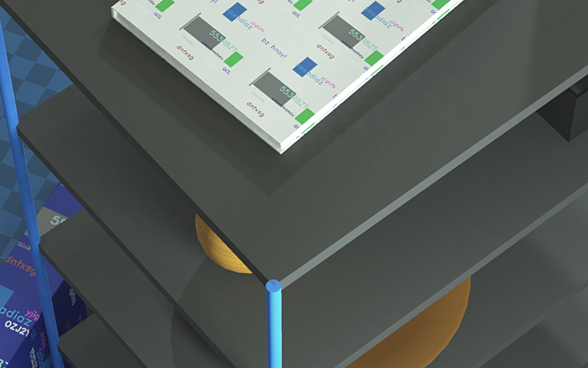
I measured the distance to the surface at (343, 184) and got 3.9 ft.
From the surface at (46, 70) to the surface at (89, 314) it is 1.1 ft.
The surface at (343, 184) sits 3.9 ft from the camera.
